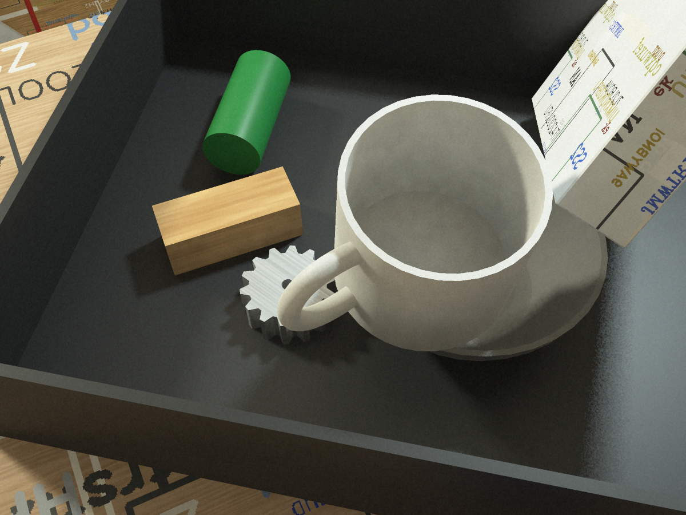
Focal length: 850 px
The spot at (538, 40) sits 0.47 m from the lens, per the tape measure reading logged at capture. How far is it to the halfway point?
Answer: 0.235 m.
